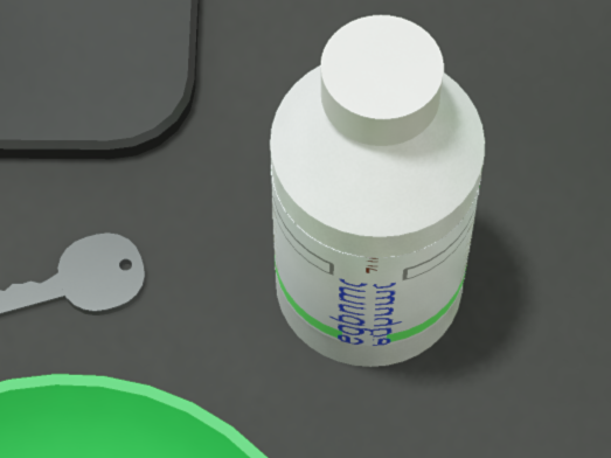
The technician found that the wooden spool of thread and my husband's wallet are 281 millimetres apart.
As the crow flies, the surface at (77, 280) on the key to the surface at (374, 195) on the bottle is 125 millimetres.
